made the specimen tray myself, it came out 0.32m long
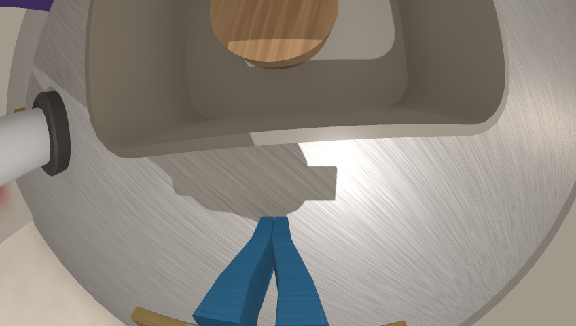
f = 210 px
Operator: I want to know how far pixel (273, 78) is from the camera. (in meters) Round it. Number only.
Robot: 0.1
